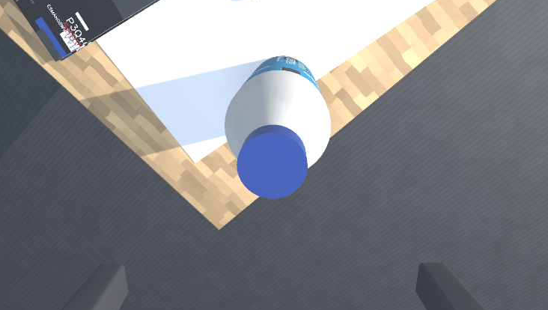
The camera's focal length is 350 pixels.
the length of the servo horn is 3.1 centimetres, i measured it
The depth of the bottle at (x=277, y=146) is 15 centimetres.
